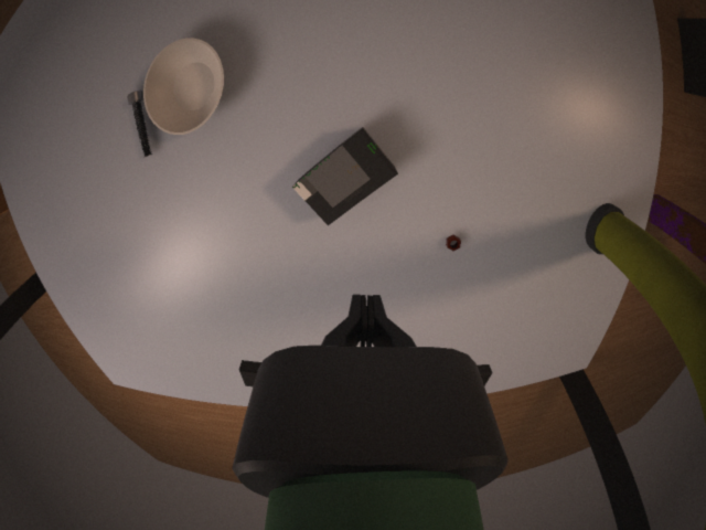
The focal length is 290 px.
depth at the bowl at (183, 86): 0.28m
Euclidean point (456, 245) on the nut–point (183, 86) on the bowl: 0.438m
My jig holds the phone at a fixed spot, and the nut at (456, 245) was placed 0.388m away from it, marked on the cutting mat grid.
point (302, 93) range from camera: 0.296m
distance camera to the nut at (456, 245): 0.388m
